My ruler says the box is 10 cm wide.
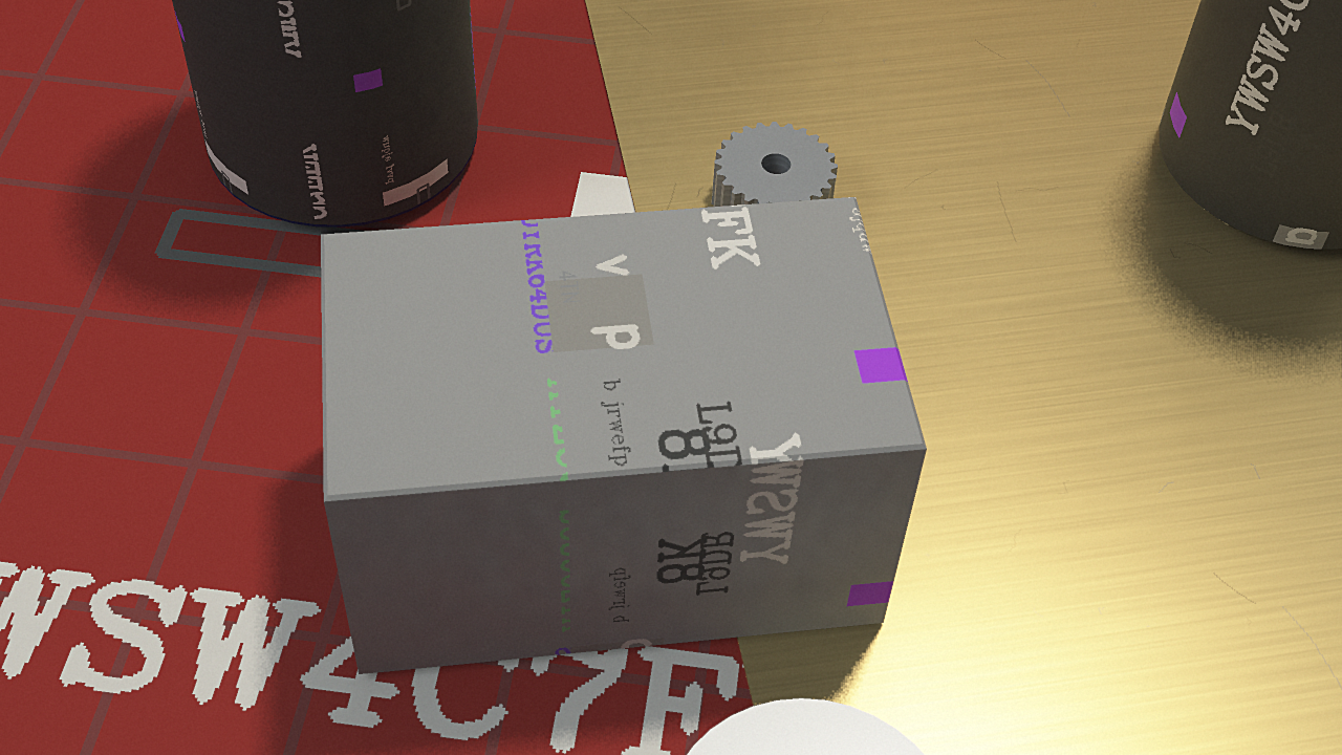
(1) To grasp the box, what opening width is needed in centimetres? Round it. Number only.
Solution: 10
